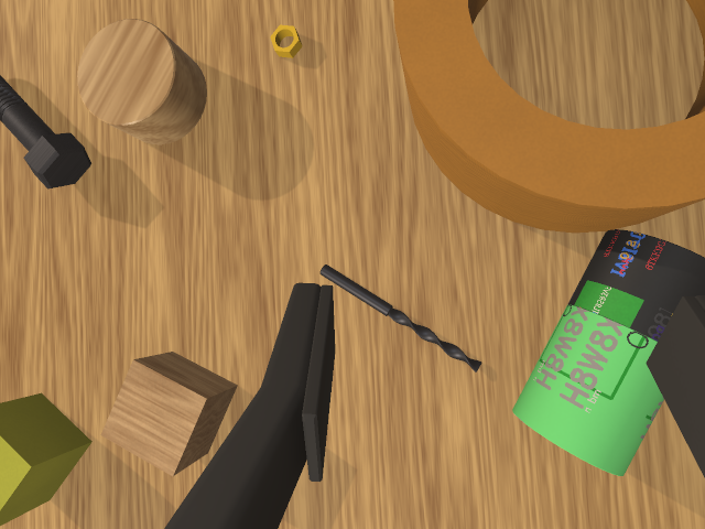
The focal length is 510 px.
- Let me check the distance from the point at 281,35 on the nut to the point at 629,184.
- About 5.2 inches
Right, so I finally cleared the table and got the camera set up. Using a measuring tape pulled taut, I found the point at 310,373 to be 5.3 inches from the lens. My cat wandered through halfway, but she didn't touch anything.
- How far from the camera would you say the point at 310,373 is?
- 5.3 inches
